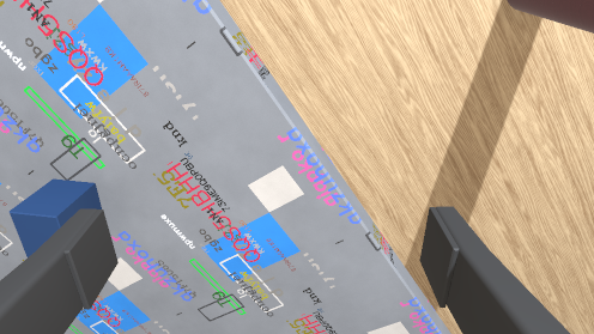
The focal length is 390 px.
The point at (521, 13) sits 82.2 cm from the camera.
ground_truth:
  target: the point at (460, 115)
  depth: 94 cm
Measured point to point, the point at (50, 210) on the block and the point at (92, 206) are 4.1 cm apart.
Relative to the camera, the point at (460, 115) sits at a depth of 94 cm.
